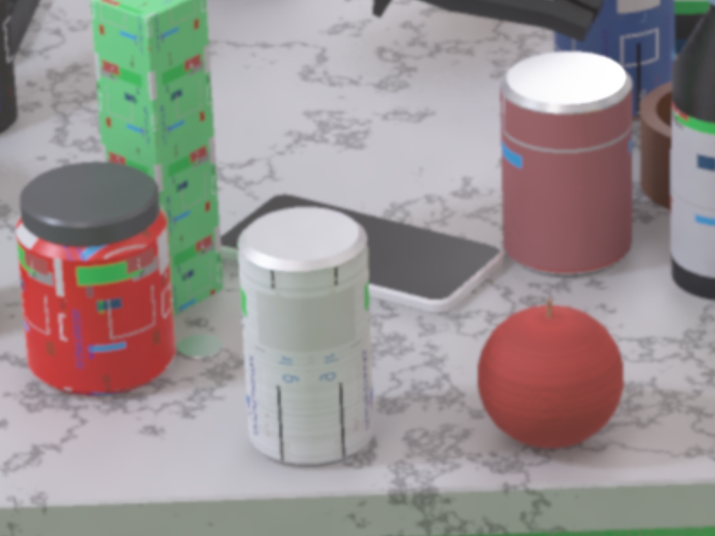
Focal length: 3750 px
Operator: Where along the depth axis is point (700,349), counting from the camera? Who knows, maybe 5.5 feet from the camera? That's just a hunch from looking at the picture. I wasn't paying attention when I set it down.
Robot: Roughly 6.7 feet from the viewpoint.
